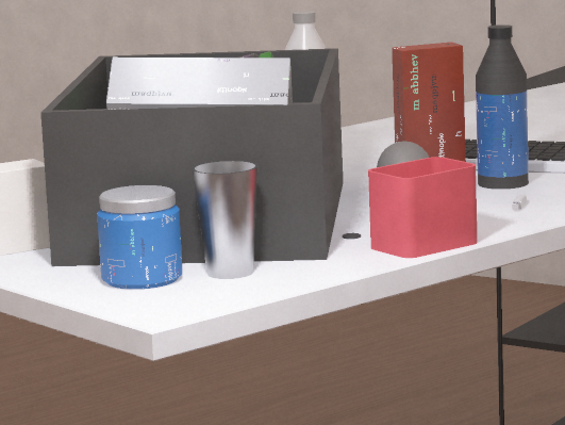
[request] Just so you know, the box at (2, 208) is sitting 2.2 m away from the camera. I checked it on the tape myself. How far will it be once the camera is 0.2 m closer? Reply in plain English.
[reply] It works out to 2 m.
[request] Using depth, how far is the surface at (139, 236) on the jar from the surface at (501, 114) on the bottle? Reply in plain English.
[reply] Straight-line distance, the surface at (139, 236) on the jar to the surface at (501, 114) on the bottle: 0.5 m.
